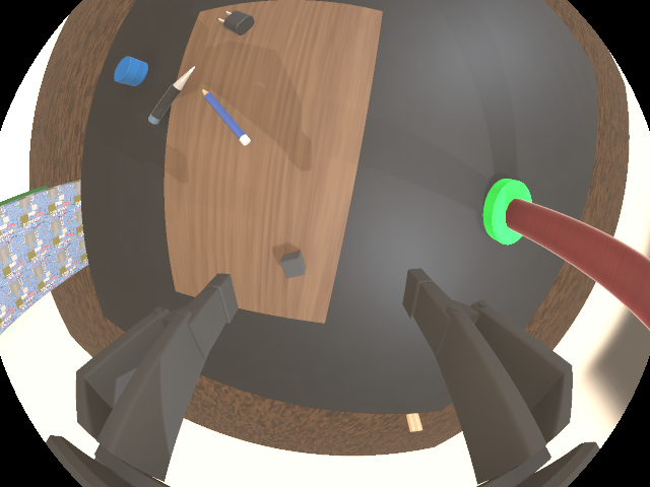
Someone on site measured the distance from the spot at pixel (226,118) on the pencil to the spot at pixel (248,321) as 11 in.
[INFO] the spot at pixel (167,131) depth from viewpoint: 8 in
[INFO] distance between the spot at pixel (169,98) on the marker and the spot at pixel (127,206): 7 in
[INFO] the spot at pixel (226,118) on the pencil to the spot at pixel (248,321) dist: 11 in
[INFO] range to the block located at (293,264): 9 in
